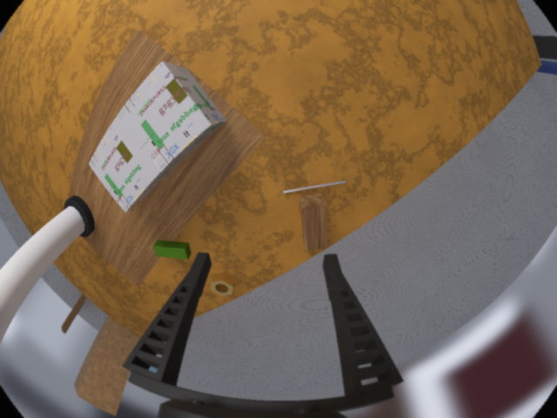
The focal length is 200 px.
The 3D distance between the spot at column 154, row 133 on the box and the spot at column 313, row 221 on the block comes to 20.4 centimetres.
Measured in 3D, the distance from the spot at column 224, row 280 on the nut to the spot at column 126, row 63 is 37.3 centimetres.
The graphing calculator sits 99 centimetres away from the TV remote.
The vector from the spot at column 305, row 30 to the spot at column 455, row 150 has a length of 28.1 centimetres.
